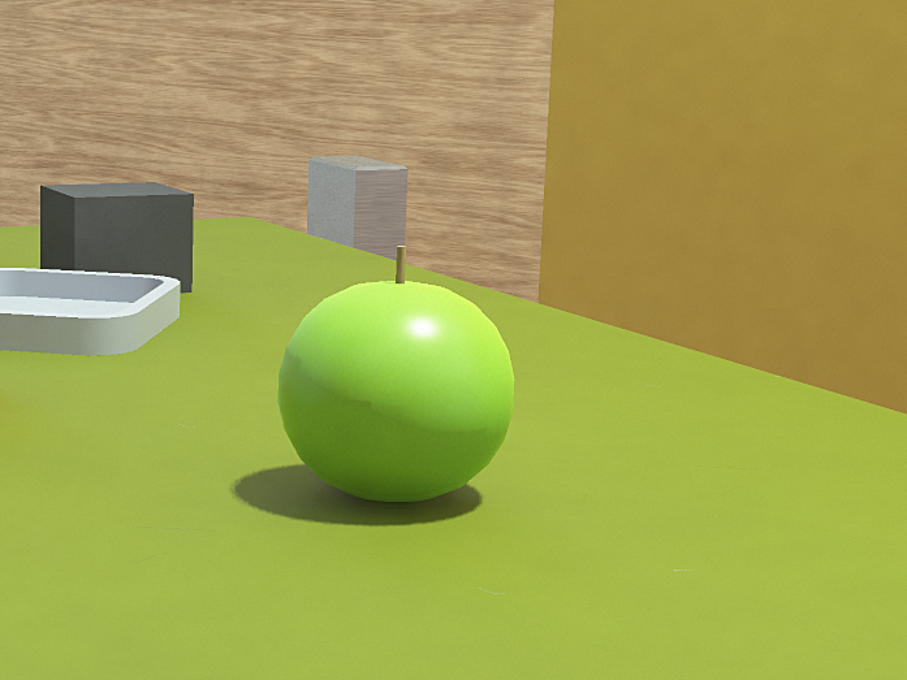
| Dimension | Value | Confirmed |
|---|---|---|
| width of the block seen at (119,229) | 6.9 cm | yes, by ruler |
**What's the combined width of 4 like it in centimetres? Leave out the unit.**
27.6

